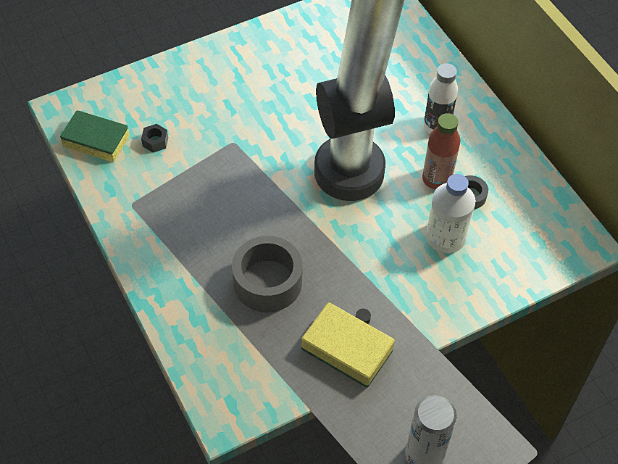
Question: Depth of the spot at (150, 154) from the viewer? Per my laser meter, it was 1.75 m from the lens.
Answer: 1.75 m

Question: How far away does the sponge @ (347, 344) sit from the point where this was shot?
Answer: 1.53 m

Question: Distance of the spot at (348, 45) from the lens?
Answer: 1.43 m

